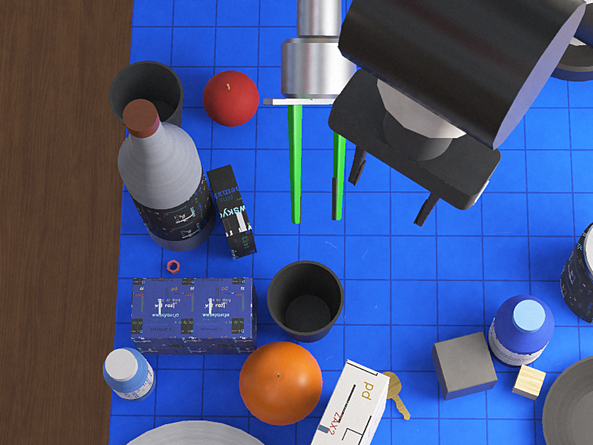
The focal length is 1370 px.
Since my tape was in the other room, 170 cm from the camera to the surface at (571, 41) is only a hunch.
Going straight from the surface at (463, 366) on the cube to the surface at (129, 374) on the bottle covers 33 cm.
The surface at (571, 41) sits 147.4 cm from the camera.
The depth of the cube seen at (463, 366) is 136.6 cm.
